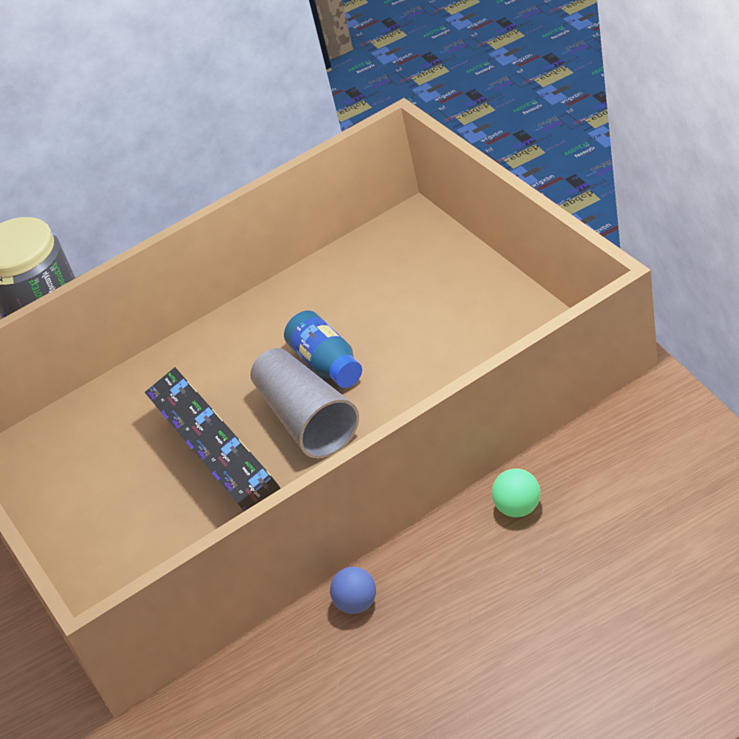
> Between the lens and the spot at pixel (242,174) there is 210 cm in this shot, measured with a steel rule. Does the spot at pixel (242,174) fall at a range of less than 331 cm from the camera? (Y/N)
Y
